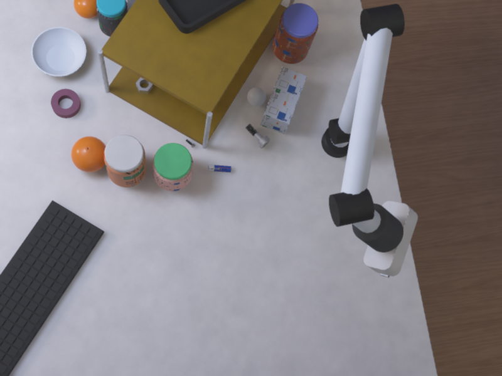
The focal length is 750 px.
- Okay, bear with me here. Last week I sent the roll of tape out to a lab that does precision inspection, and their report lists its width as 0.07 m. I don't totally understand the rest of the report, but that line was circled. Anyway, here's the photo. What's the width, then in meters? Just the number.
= 0.07
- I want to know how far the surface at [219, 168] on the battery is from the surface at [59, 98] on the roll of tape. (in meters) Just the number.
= 0.42
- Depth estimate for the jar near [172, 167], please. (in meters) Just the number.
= 1.72
